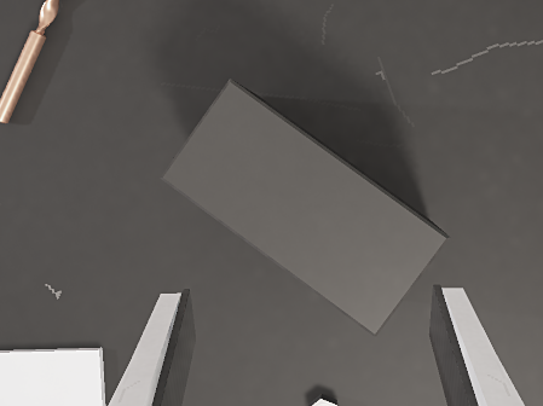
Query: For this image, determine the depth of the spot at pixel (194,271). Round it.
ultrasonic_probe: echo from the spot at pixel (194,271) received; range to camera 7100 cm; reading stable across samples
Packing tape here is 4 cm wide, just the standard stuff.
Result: 7100 cm can't be right. It looks like about 23 cm.
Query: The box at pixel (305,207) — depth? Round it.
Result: 17 cm.
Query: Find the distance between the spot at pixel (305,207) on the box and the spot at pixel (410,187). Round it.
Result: 6 cm.
